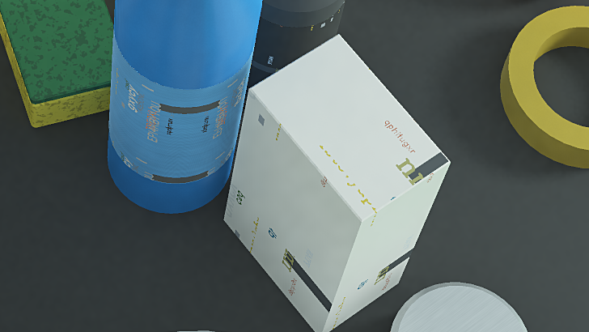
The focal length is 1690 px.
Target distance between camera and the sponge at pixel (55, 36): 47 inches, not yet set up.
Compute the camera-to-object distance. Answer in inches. 40.8
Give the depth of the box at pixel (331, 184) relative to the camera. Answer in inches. 34.2
